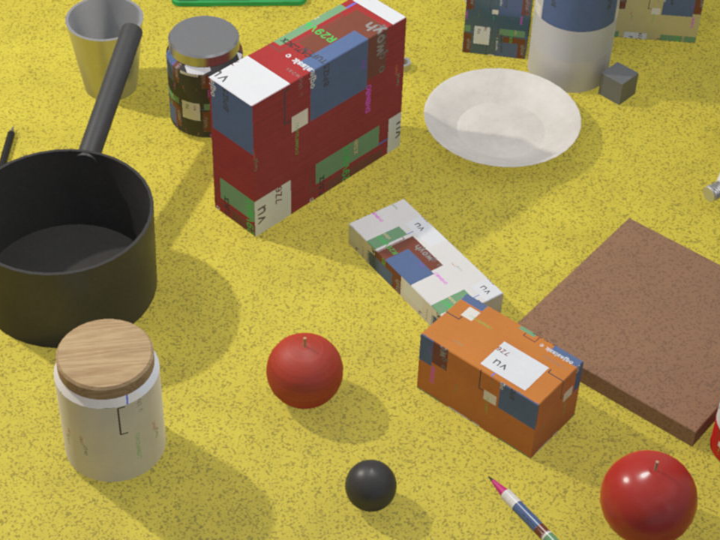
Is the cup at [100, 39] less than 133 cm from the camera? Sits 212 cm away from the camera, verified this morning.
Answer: No
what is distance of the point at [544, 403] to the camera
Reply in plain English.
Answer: 165 cm from the camera.
